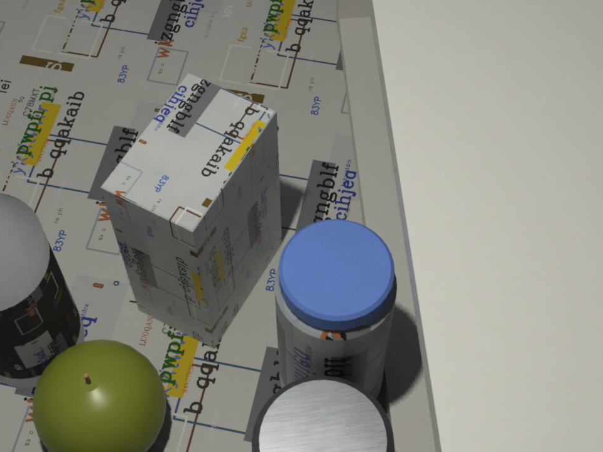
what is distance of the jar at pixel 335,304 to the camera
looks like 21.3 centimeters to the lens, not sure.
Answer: about 52.9 centimeters
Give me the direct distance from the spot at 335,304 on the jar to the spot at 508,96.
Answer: about 14.3 centimeters
